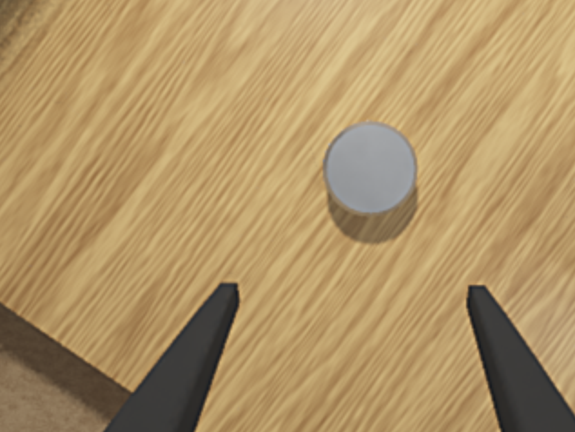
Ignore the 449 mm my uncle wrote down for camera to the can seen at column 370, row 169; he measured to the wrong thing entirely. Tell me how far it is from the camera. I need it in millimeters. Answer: Estimated at 373 mm.
